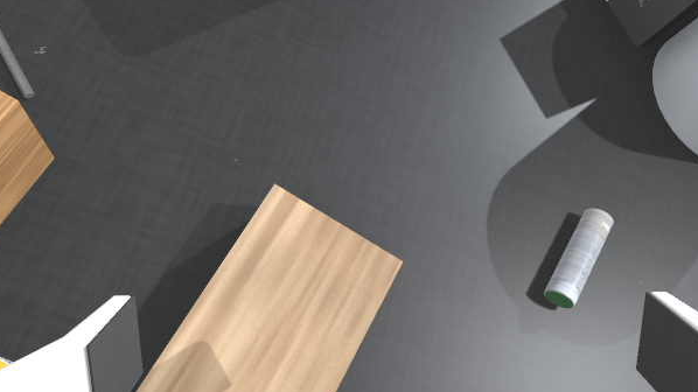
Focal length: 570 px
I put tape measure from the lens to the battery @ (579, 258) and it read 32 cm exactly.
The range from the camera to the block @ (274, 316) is 25 cm.
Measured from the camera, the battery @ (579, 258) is 32 cm away.
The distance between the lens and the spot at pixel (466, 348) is 31 cm.
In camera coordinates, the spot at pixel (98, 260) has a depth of 28 cm.
